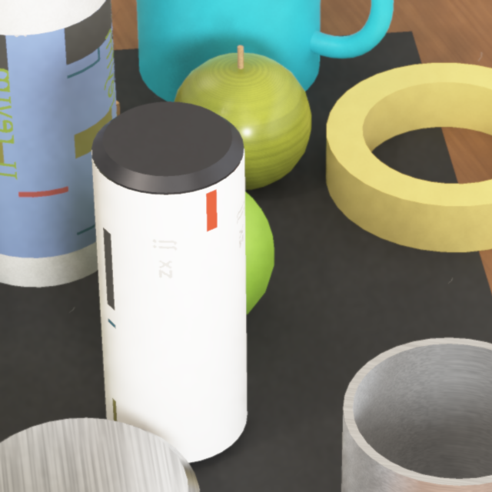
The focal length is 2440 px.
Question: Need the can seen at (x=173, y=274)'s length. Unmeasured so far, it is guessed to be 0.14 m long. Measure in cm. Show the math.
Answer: Depth: about 88.0 cm
Edge pixels: (167, 101), (172, 445)
Apparent size = sqrt((172 - 167)^2 + (445 - 101)^2) = 344 px
Actual size = depth * apparent size / focal length = 88.0 * 344 / 2440 = 12.4 cm
